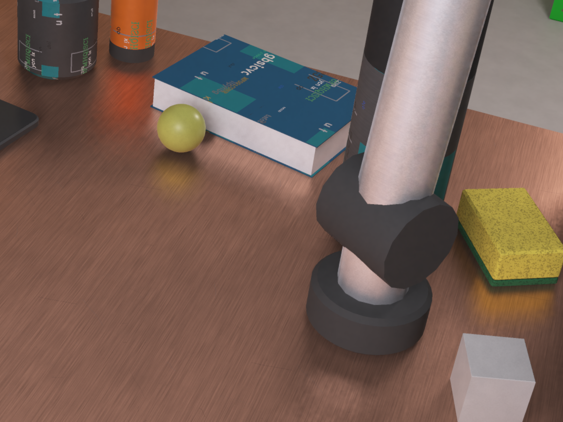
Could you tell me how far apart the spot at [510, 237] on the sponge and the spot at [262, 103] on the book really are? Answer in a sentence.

I get 26.7 cm.

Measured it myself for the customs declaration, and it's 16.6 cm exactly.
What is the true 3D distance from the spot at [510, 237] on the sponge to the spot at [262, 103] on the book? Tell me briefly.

Straight line: 16.6 cm.

